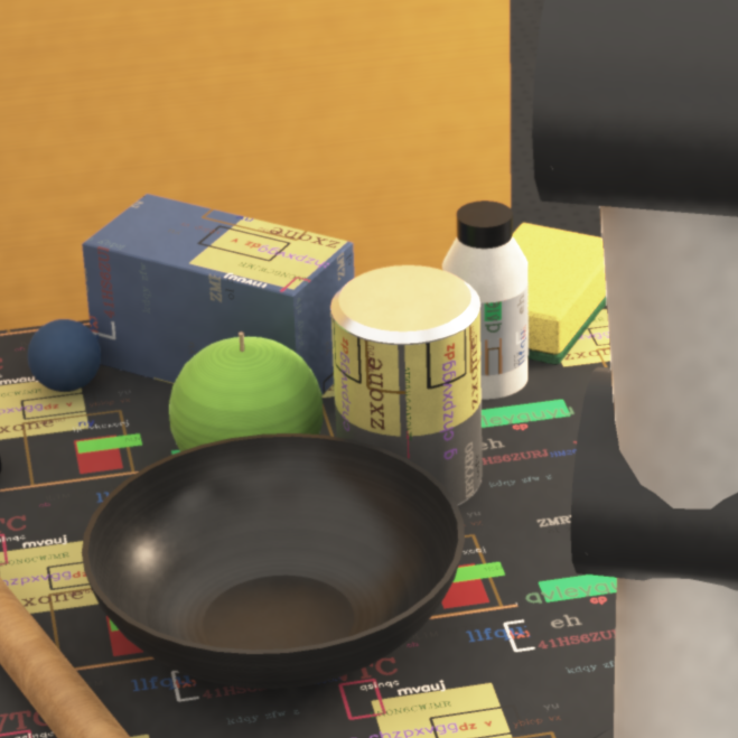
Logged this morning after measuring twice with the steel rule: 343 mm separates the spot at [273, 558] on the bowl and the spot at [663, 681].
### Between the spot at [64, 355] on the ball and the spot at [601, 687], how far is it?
413 mm

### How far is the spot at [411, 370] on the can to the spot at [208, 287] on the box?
183 mm

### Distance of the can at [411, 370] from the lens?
1429 mm

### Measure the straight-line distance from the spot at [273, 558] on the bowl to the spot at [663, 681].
343 mm

